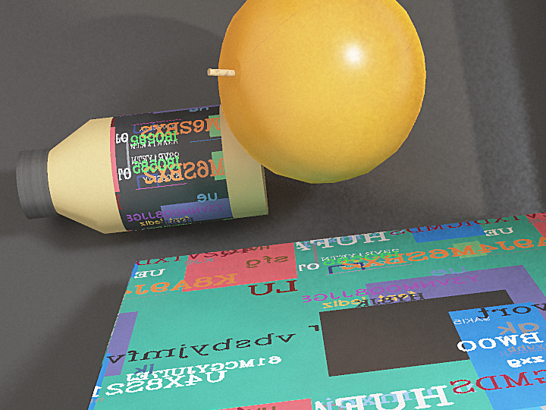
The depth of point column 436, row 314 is 0.35 m.
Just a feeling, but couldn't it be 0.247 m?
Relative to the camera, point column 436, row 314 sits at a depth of 0.35 m.
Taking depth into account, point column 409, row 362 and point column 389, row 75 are 0.108 m apart.
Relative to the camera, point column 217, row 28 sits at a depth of 0.495 m.
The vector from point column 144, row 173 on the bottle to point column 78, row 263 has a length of 0.068 m.
